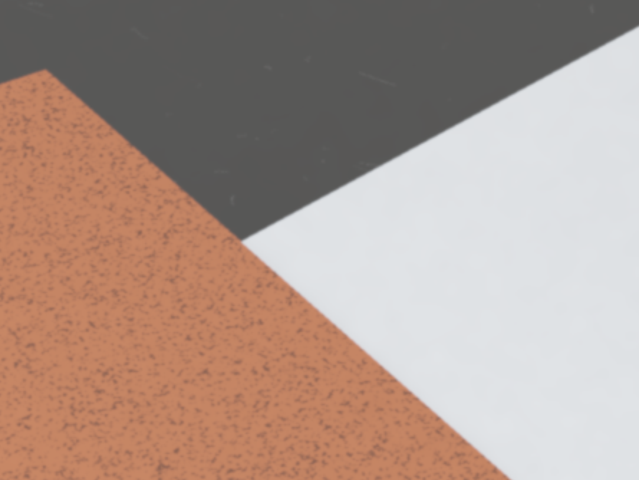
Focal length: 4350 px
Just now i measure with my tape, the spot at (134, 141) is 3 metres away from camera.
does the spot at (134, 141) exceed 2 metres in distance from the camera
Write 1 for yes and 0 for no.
1
